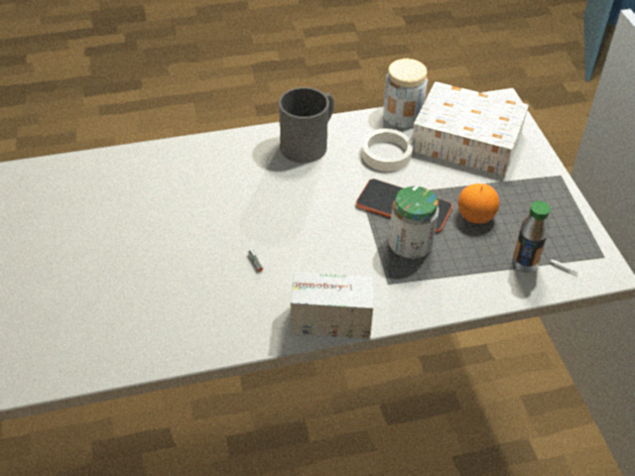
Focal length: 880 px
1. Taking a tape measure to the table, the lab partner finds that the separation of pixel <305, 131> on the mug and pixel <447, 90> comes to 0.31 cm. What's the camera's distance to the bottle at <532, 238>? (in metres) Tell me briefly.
Around 1.4 m.
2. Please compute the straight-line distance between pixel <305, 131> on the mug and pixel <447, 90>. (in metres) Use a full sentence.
It looks closer to 0.31 m, so I'd double-check that 0.31 cm.
